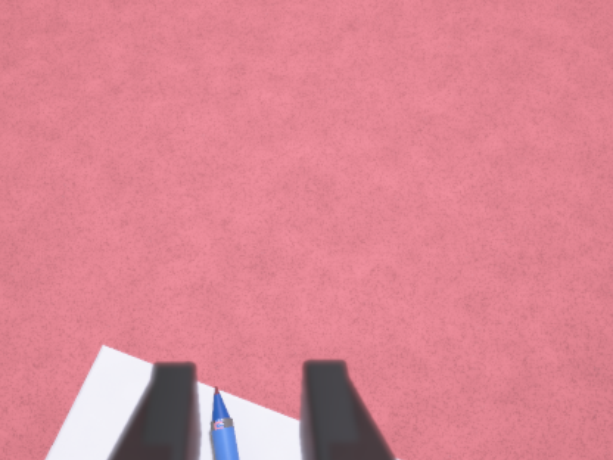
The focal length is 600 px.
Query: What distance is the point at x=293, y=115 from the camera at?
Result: approx. 124.7 centimetres
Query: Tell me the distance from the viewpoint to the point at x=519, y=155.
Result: approx. 124.1 centimetres
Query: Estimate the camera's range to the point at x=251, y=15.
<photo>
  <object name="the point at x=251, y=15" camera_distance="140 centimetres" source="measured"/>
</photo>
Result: 140 centimetres
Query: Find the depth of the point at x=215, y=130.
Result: approx. 124.7 centimetres
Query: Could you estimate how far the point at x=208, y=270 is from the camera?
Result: approx. 110 centimetres
